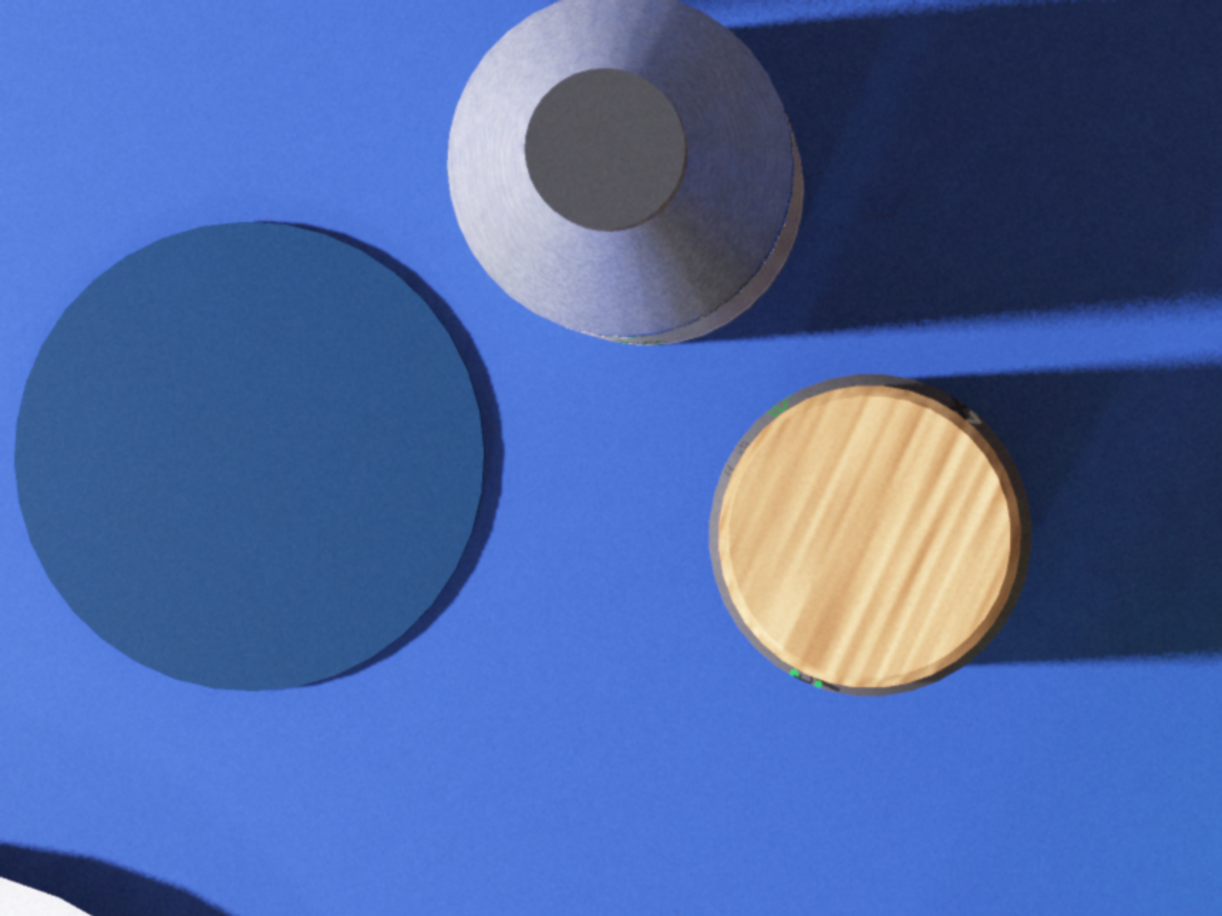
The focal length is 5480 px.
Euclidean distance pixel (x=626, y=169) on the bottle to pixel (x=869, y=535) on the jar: 8.8cm
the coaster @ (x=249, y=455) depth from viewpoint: 119.7cm
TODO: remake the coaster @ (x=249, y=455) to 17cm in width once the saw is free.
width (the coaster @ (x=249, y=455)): 10.2cm
